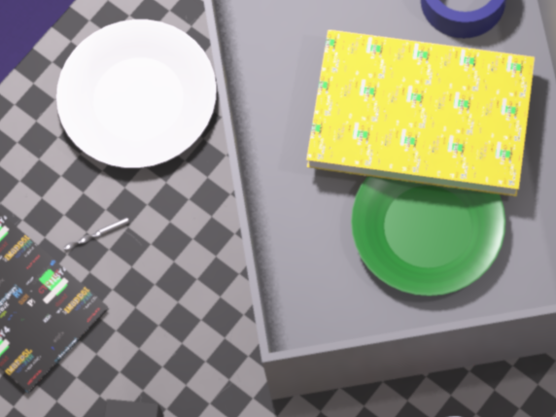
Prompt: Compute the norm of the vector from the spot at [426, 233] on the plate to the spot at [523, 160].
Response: 0.15 m.

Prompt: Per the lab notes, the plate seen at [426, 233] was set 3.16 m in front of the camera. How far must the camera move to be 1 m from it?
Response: 2.16 m.

